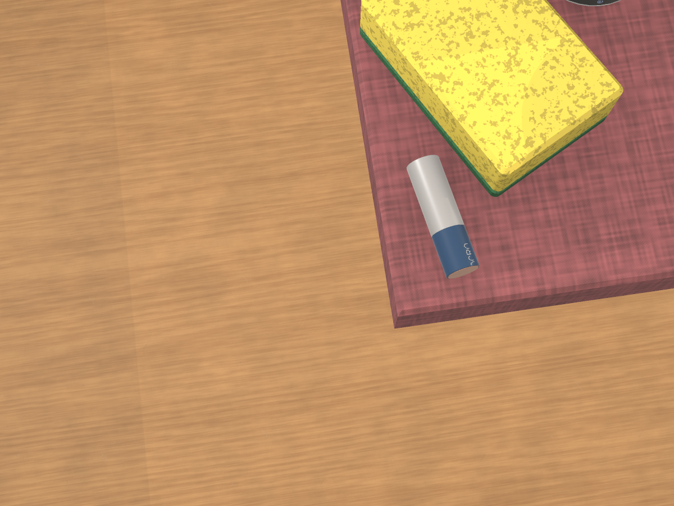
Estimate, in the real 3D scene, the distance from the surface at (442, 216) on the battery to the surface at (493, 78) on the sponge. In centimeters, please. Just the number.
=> 5.9
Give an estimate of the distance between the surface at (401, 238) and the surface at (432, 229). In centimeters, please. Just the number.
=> 1.6
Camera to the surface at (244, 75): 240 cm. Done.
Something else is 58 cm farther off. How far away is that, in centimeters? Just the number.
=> 298
